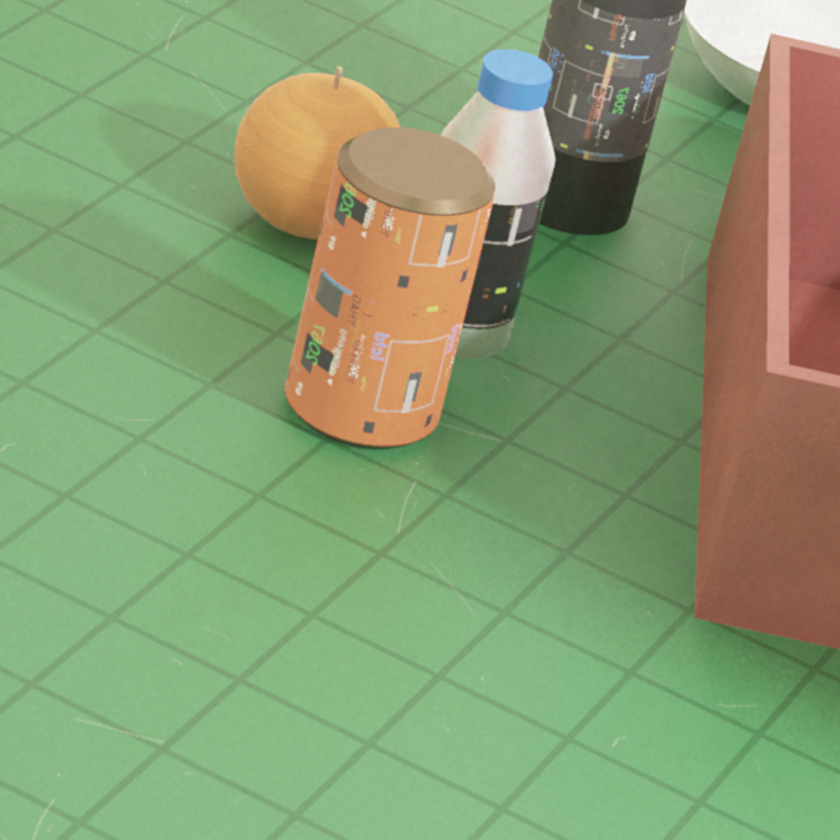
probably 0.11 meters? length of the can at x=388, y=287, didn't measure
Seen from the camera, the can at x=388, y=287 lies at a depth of 1.69 meters.
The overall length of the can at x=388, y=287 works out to 0.13 meters.
